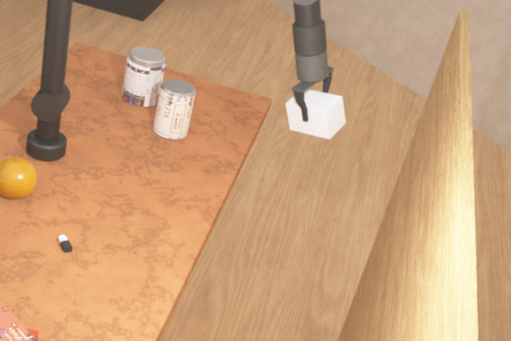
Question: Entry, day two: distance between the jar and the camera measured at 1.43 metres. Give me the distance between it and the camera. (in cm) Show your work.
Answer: Distance from the camera ~ 143.0 cm (as stated)
No estimate is needed, so the answer is 143.0 cm.
